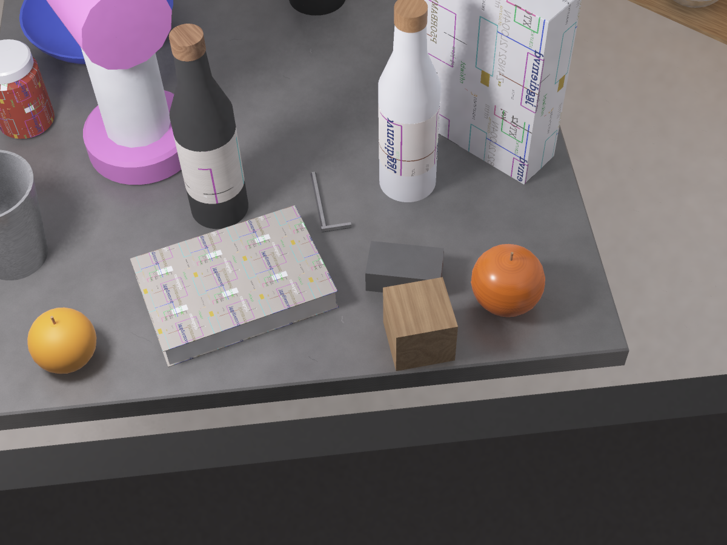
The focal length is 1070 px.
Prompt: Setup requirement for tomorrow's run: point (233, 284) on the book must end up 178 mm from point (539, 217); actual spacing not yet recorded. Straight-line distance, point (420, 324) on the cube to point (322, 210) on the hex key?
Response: Approx. 208 mm

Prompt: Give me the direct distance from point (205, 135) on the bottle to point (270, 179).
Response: Approx. 158 mm

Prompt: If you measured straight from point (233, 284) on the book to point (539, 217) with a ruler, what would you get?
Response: Approx. 323 mm

